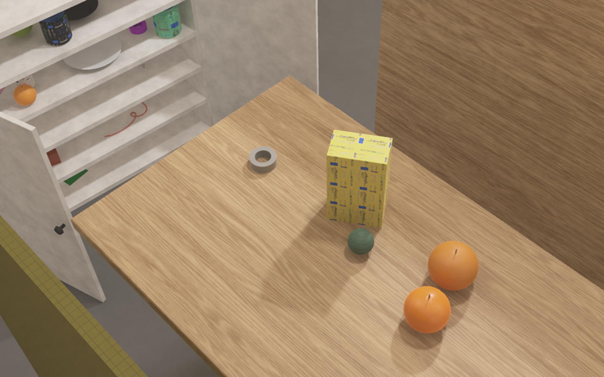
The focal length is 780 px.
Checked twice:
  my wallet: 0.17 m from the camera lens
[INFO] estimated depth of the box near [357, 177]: 1.3 m.
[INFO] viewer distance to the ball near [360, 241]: 1.32 m.
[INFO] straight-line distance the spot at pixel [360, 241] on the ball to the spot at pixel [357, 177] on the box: 0.11 m.
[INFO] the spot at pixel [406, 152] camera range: 2.04 m.
